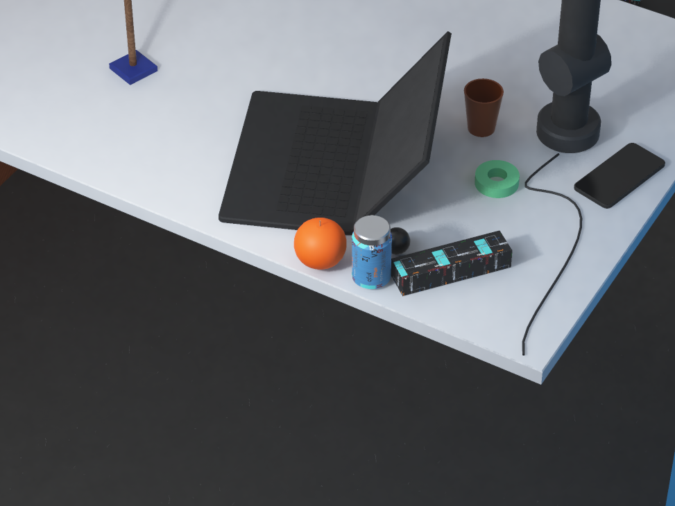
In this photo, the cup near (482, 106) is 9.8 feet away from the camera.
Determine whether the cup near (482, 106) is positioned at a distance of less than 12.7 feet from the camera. yes
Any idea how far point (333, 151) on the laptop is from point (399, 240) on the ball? about 0.7 feet
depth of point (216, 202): about 9.6 feet
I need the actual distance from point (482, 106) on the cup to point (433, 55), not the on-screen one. about 0.3 feet
